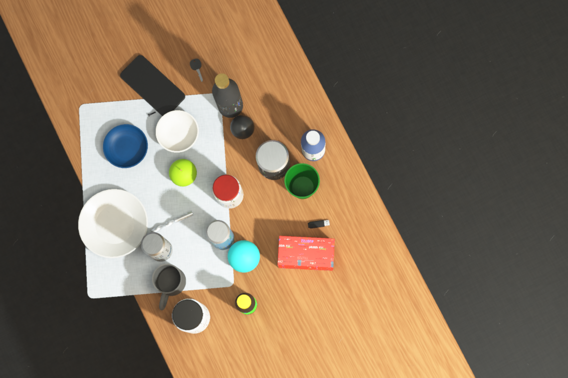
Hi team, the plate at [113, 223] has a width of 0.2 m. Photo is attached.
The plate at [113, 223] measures 0.2 m across.
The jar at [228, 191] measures 0.08 m across.
